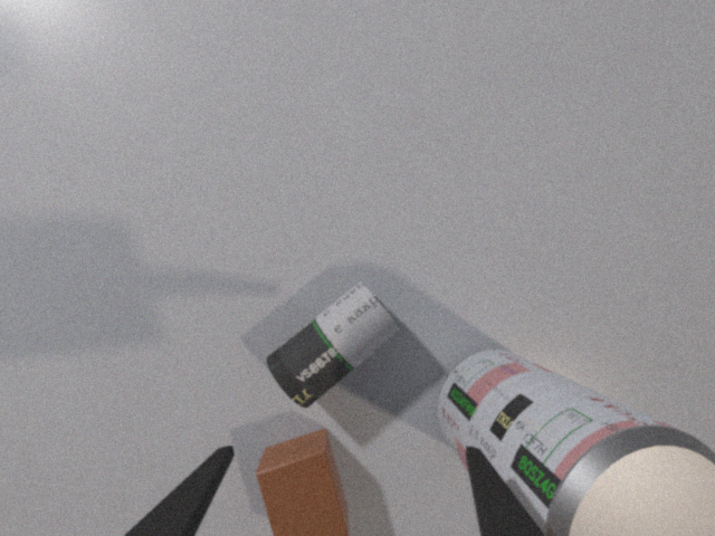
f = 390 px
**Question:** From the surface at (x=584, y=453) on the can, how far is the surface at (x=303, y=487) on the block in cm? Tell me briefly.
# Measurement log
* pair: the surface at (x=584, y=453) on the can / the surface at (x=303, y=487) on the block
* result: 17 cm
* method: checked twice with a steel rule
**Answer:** You said it's 17 cm.

